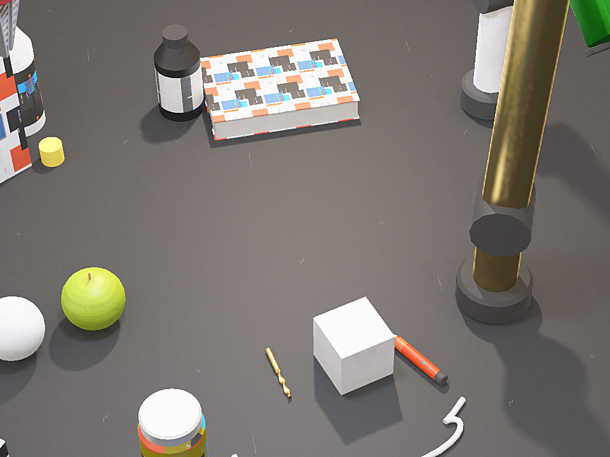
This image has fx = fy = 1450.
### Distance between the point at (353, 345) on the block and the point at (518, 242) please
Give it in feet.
about 0.6 ft

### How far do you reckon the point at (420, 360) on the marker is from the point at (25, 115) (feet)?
about 1.9 ft

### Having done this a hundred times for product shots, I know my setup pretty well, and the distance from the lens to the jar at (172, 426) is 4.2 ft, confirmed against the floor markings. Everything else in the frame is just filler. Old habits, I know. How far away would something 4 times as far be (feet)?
16.8 ft

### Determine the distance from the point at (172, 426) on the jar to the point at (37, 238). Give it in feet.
about 1.5 ft

